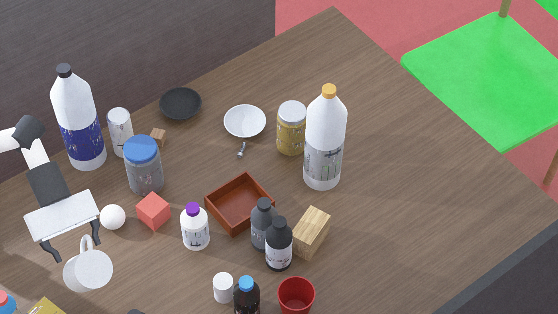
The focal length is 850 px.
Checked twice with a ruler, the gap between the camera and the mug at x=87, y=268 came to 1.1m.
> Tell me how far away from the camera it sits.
1.1m
